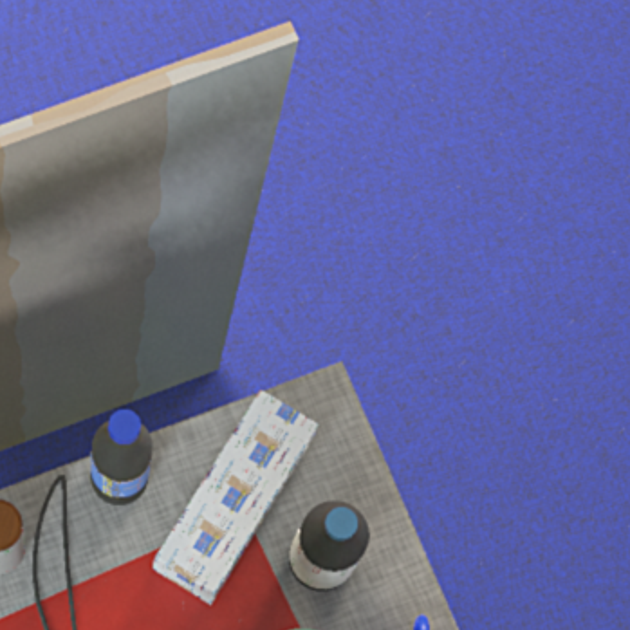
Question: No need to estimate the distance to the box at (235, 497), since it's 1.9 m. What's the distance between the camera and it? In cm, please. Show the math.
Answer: Depth = 190.0 cm (given)
So the depth is 190.0 cm.
